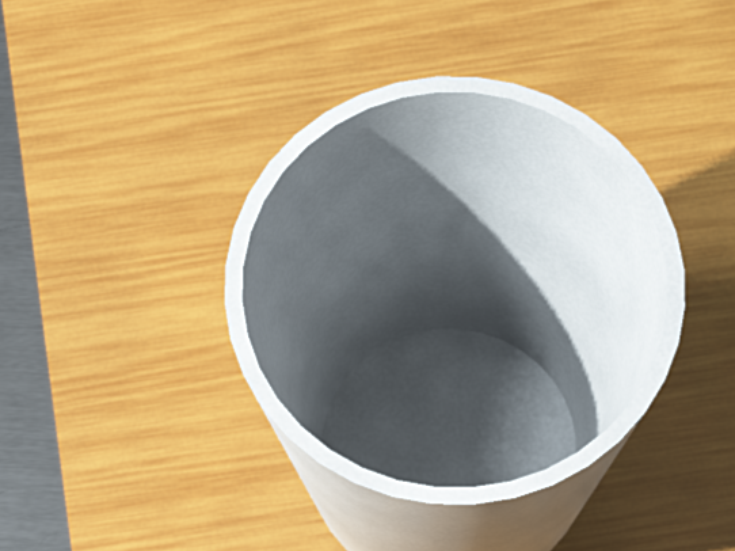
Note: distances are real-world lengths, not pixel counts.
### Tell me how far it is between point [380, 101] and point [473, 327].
8.8 centimetres

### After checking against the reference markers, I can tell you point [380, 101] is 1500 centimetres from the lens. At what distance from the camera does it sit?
1500 centimetres can't be right. It looks like about 64.3 centimetres.

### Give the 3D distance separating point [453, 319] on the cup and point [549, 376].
2.2 centimetres

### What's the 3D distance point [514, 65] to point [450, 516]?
14.8 centimetres

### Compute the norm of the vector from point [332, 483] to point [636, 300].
6.7 centimetres

